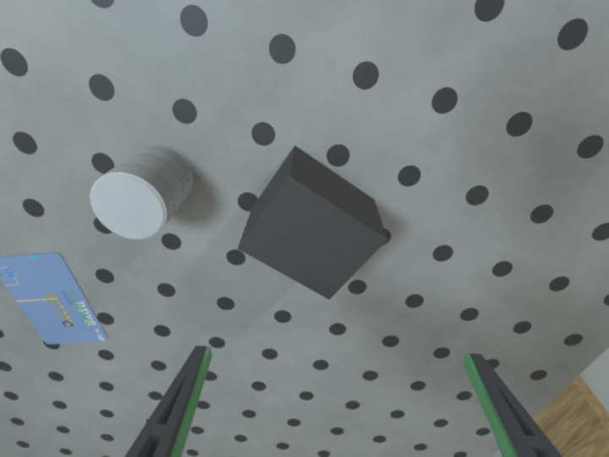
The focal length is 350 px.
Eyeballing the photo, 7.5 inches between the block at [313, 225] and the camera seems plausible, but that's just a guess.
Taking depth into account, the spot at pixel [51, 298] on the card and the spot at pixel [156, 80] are 7.3 inches apart.
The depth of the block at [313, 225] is 6.6 inches.
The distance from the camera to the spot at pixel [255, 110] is 7.3 inches.
